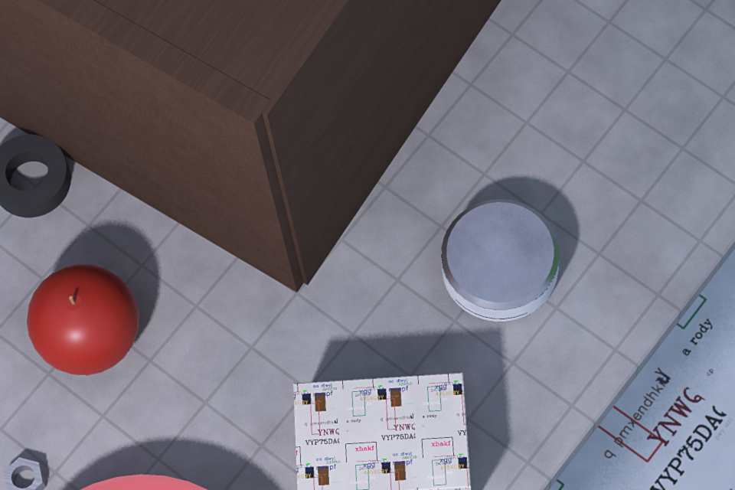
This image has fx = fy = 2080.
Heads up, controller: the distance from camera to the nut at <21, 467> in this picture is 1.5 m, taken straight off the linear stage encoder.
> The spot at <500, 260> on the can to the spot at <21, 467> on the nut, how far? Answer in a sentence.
Measured in 3D, the distance from the spot at <500, 260> on the can to the spot at <21, 467> on the nut is 0.38 m.
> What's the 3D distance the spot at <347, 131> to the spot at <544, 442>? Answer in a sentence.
A string stretched from the spot at <347, 131> to the spot at <544, 442> would measure 0.27 m.
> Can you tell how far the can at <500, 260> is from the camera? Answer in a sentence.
The distance between the lens and the can at <500, 260> is 1.51 m.
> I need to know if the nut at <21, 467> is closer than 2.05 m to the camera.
Yes.
